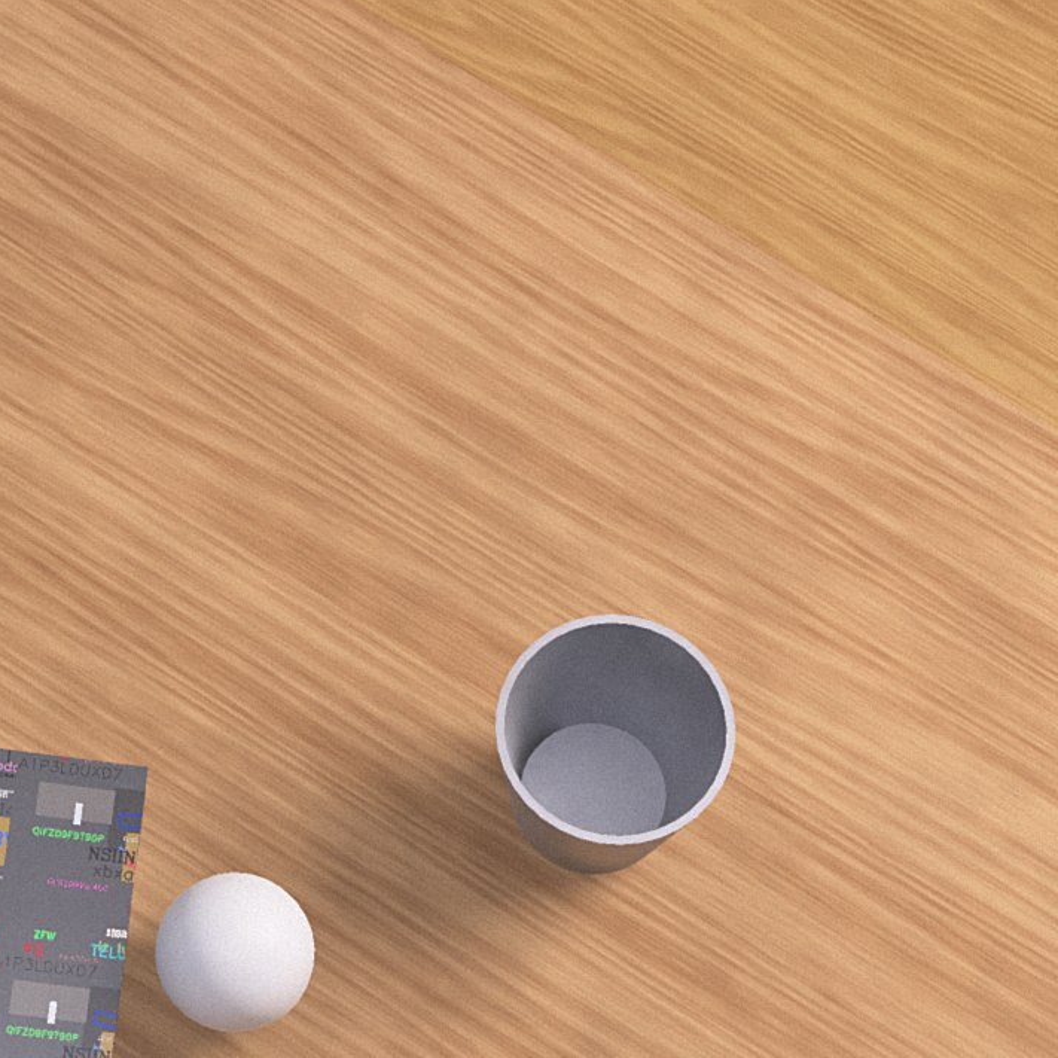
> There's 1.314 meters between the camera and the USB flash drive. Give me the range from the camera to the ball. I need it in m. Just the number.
2.1
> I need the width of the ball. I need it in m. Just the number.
0.06
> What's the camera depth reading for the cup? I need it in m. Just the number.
2.18
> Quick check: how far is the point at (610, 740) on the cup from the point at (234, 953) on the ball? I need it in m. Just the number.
0.18
